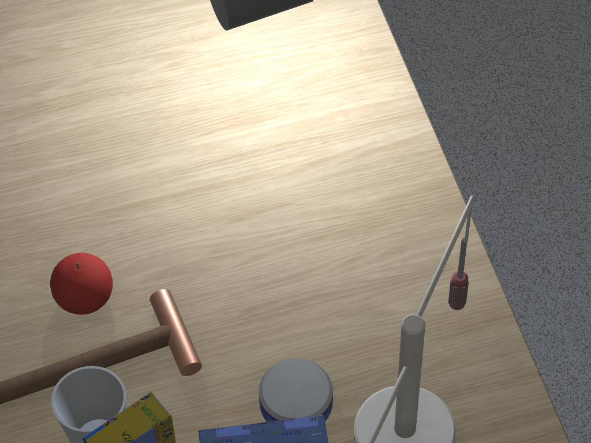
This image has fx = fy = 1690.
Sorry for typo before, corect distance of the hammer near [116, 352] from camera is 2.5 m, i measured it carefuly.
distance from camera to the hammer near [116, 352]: 2.5 m
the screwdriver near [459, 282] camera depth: 2.46 m
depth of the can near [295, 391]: 2.44 m
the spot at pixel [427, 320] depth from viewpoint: 2.56 m
